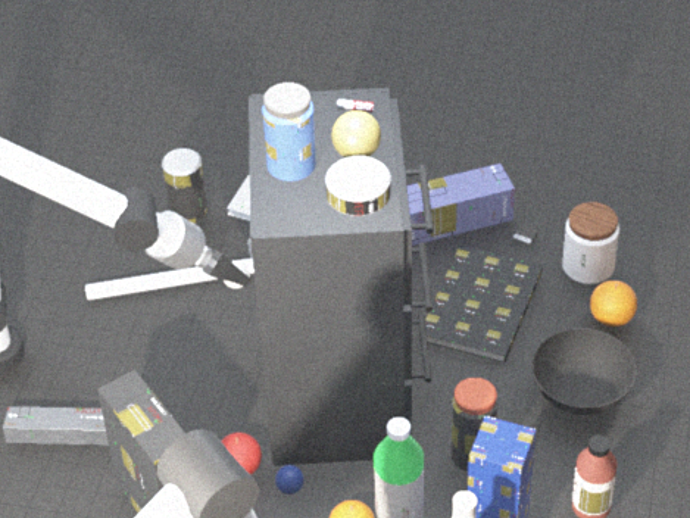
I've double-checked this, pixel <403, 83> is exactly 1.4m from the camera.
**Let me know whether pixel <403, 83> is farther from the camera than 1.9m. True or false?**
false

